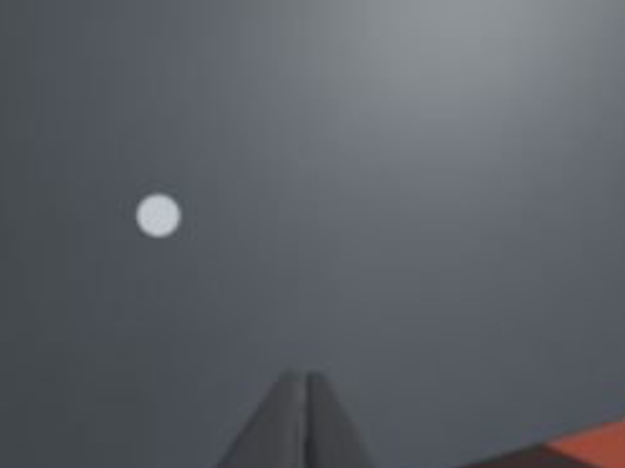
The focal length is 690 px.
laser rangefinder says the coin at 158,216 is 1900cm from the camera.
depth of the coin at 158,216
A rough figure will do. 1900cm can't be right. It looks like about 35cm.
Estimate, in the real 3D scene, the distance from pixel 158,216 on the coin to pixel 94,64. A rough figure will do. 8cm.
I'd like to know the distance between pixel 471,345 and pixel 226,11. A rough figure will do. 24cm.
